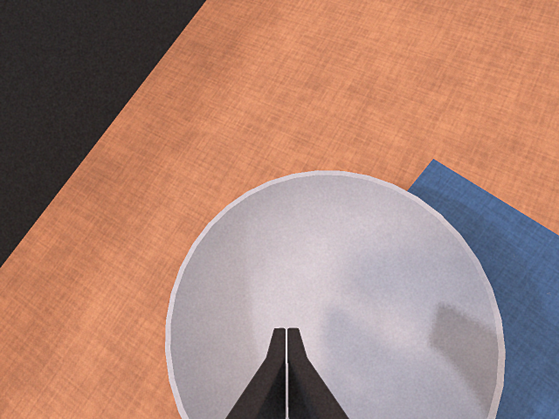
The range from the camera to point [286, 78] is 29.3 cm.
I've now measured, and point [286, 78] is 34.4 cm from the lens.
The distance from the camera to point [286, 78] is 34.4 cm.
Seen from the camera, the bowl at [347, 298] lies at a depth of 26.2 cm.
